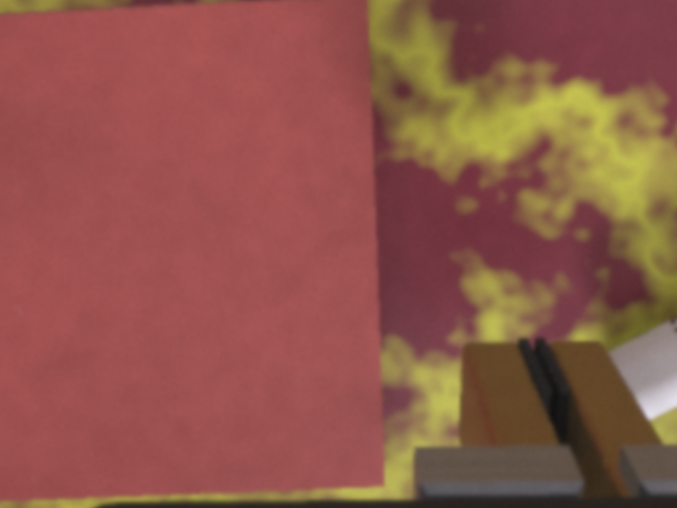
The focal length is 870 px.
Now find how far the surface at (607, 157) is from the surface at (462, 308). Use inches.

1.6 in

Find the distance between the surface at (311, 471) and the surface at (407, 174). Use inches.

2.5 in

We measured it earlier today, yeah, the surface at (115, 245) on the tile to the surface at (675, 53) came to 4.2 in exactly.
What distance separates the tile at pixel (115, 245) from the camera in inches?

6.3 in

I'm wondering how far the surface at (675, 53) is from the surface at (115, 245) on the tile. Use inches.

4.2 in

